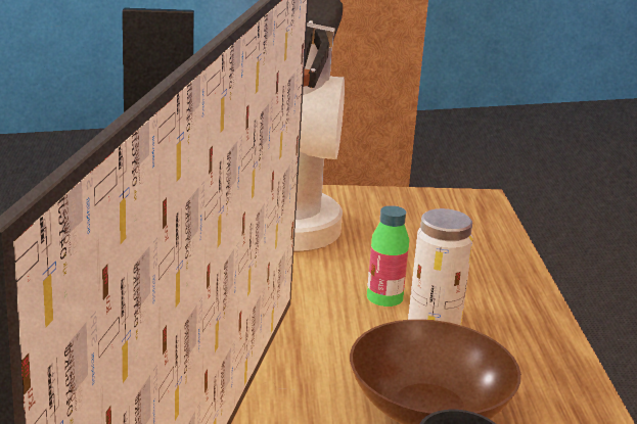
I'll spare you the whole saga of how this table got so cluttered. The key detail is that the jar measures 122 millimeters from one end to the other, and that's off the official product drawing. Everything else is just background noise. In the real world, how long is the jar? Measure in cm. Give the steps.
Real size = 12.2 cm (as stated)
Answer: 12.2 cm
